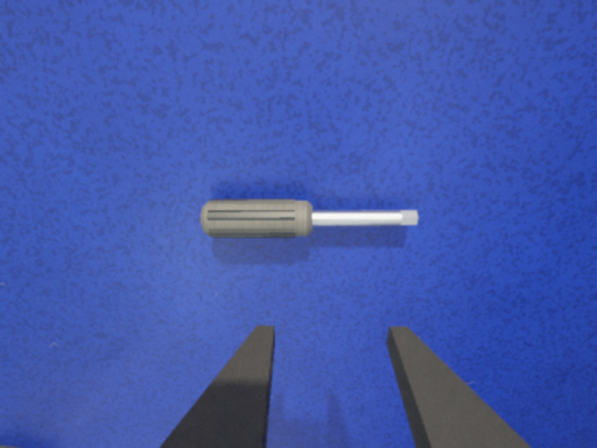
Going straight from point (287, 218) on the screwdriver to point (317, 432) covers 24.7 cm.
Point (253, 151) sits 18.1 cm from the camera.
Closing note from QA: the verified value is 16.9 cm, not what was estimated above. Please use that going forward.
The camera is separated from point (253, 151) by 16.9 cm.
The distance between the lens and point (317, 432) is 28.8 cm.
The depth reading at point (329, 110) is 15.9 cm.
